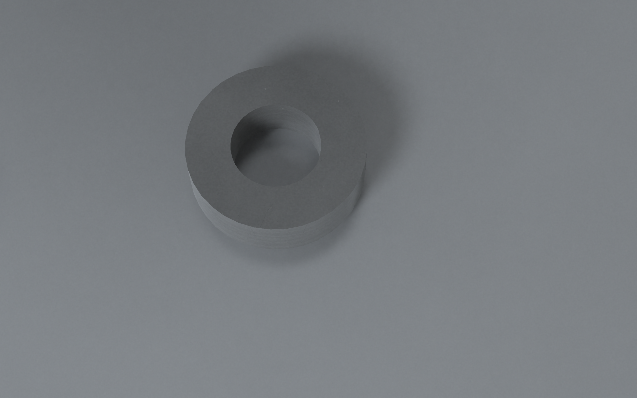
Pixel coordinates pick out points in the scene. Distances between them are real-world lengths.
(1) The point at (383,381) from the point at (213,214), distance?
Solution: From the point at (383,381) to the point at (213,214) it is 82 mm.
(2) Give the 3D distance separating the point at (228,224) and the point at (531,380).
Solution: From the point at (228,224) to the point at (531,380) it is 117 mm.
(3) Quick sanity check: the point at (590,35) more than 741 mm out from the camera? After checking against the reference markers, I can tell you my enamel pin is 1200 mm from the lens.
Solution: Nope
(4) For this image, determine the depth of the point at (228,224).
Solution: The depth at the point at (228,224) is 419 mm.
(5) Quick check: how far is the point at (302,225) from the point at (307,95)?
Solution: A straight line from the point at (302,225) to the point at (307,95) would be 50 mm long.
